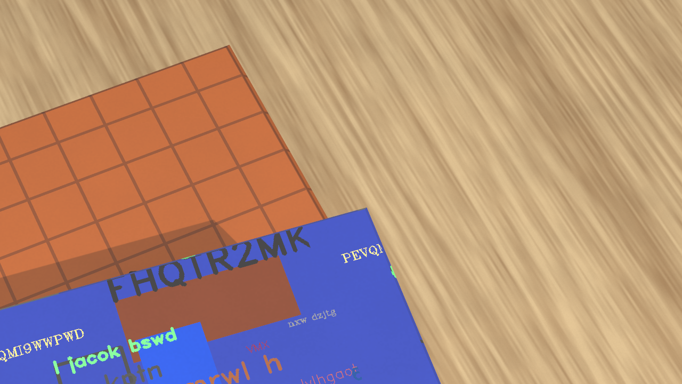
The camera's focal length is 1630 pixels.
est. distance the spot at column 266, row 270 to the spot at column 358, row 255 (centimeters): 2.2
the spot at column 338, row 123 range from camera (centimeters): 130.2
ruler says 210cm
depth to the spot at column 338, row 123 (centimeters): 210
